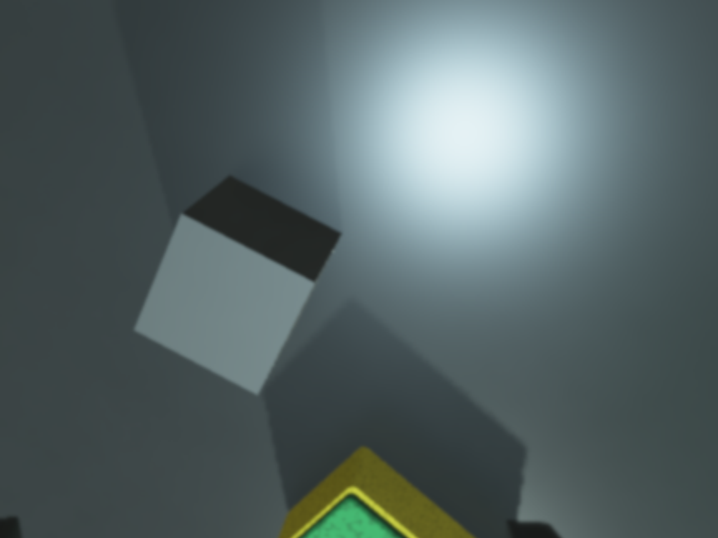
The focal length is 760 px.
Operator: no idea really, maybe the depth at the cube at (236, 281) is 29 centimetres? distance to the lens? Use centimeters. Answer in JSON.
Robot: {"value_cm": 25.8}
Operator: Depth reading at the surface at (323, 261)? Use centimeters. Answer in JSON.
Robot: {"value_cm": 27}
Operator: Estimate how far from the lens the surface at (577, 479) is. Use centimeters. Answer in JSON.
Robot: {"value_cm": 32.3}
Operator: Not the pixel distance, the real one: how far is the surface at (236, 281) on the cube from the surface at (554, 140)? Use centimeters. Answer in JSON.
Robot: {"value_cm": 12.4}
